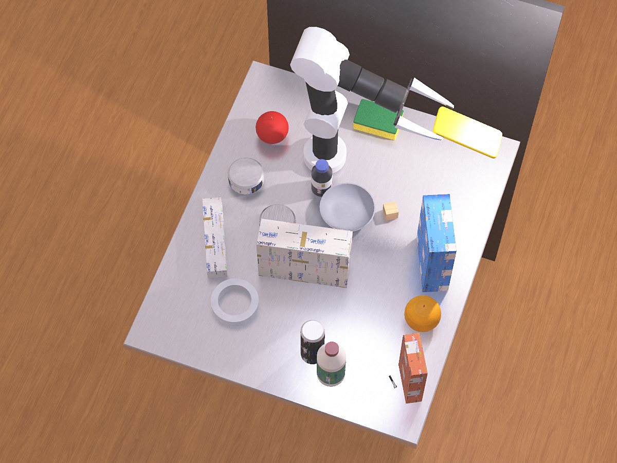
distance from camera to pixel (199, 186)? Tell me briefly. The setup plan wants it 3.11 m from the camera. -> Close to 3.3 m.
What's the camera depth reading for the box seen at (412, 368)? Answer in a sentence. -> It's about 2.91 m away.
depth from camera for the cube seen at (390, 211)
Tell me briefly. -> Looks like 3.24 m.
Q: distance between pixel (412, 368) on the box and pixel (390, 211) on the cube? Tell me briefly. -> Roughly 0.47 m.
